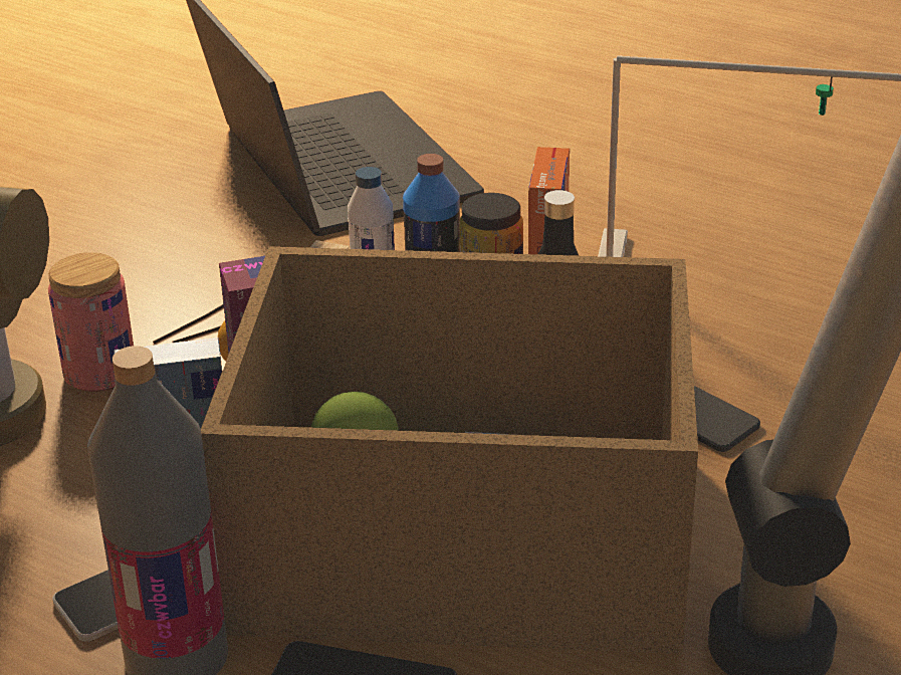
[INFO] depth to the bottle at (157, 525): 1.25 m
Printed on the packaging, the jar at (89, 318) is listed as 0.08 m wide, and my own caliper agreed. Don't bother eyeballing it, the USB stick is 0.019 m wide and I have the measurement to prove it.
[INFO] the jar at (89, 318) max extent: 0.15 m
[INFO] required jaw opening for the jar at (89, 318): 0.08 m
